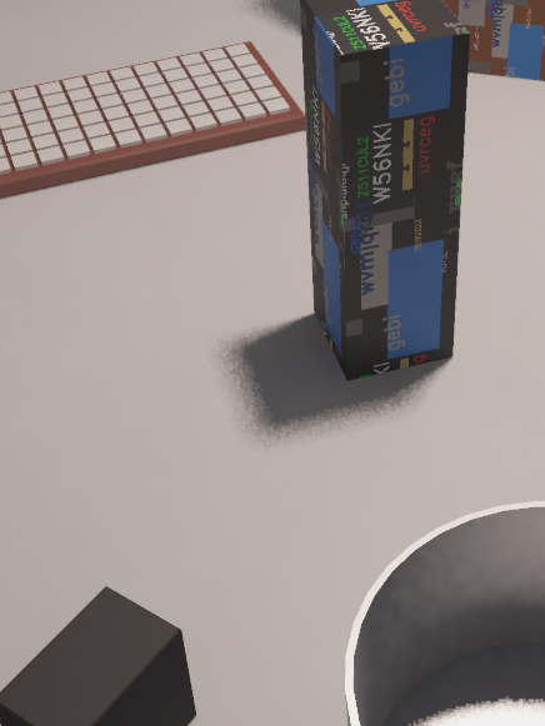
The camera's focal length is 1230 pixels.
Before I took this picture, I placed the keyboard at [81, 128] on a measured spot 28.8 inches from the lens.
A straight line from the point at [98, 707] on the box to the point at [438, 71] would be 10.5 inches long.
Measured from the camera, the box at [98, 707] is 15.2 inches away.
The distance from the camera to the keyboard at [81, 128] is 28.8 inches.
